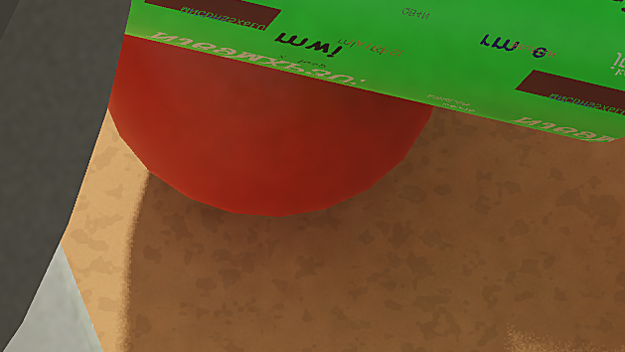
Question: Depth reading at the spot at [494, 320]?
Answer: about 96.9cm

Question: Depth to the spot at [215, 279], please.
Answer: about 97.4cm

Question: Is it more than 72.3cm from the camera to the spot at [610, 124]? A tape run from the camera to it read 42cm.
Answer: no

